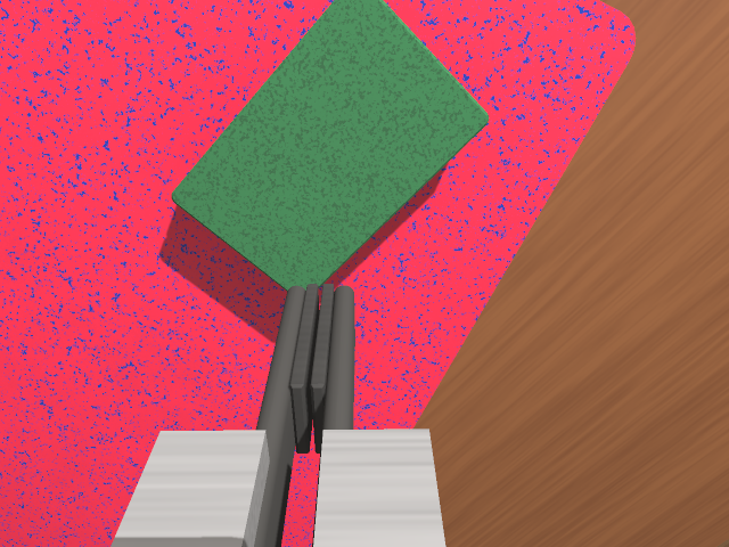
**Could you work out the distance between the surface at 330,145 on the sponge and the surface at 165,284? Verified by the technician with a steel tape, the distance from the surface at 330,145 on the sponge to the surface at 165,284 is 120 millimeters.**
120 millimeters

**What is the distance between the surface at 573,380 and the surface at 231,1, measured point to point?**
265 millimeters

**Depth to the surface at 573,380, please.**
328 millimeters

